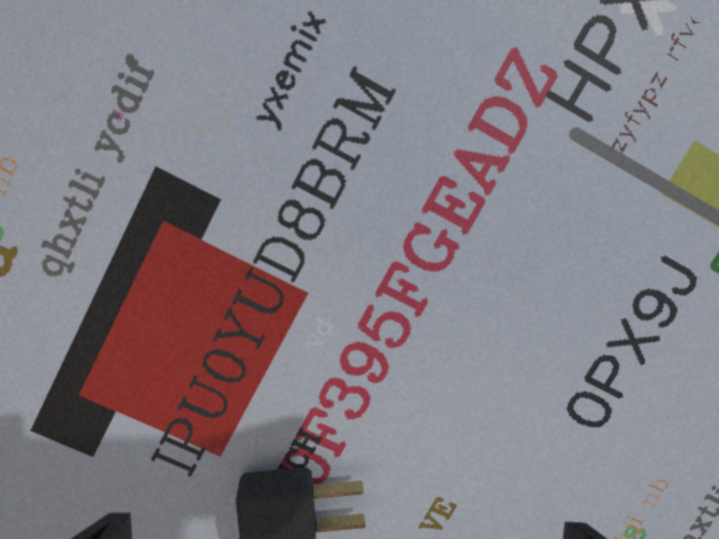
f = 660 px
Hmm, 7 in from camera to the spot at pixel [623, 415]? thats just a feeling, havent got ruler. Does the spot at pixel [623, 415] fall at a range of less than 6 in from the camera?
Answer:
no
